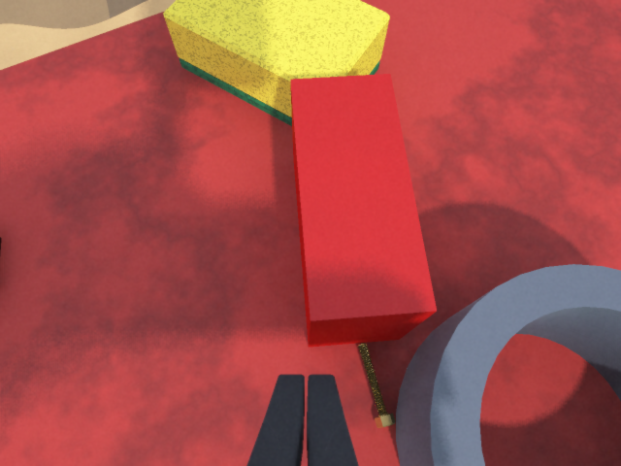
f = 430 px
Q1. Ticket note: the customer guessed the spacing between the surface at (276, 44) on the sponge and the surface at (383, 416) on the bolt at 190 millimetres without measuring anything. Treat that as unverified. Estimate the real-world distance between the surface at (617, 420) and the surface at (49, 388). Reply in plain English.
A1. Estimated: 215 millimetres.

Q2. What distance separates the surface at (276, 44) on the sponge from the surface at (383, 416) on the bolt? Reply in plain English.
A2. They're about 156 millimetres apart.

